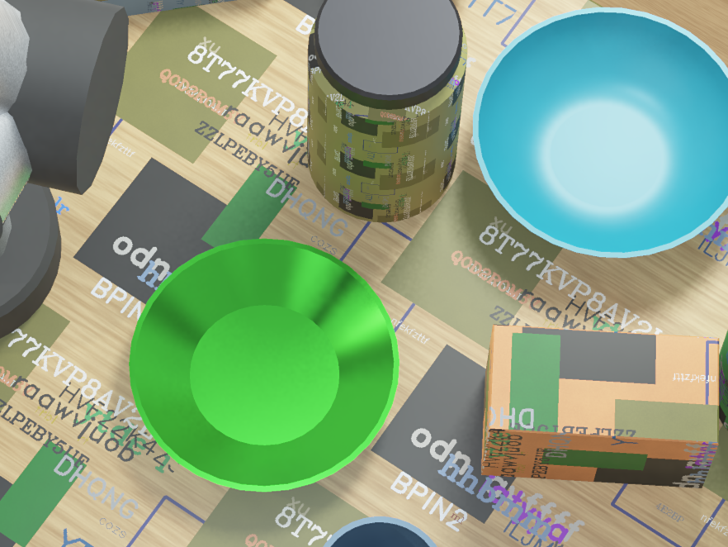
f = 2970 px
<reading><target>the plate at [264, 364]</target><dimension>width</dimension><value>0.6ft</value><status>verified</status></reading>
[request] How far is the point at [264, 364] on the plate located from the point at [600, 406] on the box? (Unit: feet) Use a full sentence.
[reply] Taking depth into account, the point at [264, 364] on the plate and the point at [600, 406] on the box are 0.8ft apart.
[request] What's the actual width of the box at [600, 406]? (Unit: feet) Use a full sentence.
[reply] The width across the box at [600, 406] works out to 0.5ft.
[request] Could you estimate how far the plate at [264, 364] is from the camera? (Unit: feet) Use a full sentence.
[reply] The depth of the plate at [264, 364] is 6.7ft.
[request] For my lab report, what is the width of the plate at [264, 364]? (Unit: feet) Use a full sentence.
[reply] The span of the plate at [264, 364] from edge to edge is 0.6ft.
